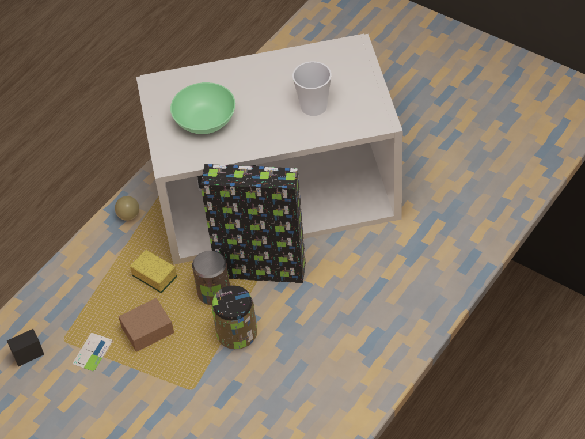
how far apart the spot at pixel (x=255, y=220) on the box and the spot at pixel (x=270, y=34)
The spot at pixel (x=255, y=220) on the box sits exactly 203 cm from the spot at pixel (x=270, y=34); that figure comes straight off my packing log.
203 cm
